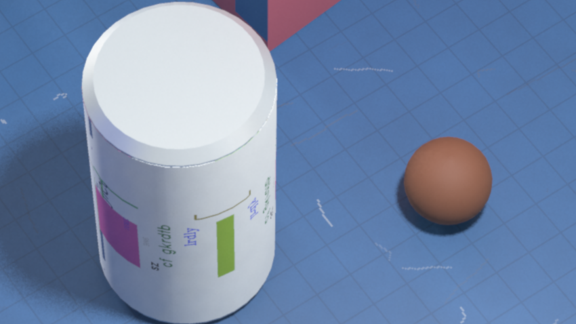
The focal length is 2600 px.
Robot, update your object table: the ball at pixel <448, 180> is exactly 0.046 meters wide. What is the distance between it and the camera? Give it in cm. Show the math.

Actual size ≈ 4.6 cm (as stated)
Opposite edges: (404, 180), (492, 180)
Size in pixels = 492 − 404 = 88 px
Depth = focal length × actual size ÷ size in pixels = 2600 × 4.6 ÷ 88 = 135.9 cm
